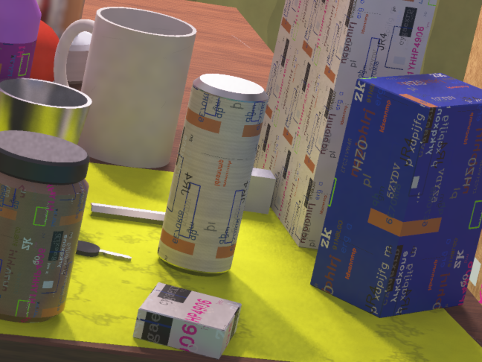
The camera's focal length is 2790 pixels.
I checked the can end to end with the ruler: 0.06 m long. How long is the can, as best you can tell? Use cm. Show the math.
Physical span ≈ 6.0 cm, as given
So the length is 6.0 cm.
